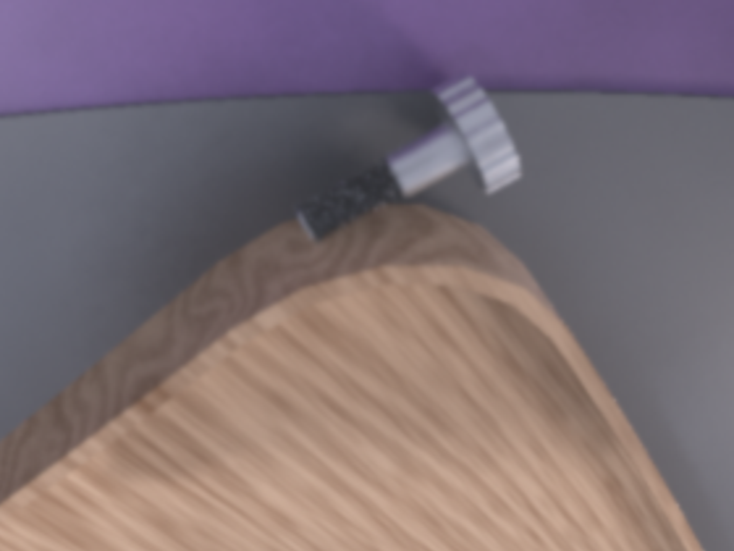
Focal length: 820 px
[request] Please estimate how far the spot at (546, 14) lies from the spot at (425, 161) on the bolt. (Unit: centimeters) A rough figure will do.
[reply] 4
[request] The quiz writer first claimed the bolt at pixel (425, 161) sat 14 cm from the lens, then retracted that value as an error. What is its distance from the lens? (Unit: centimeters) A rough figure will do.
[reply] 13
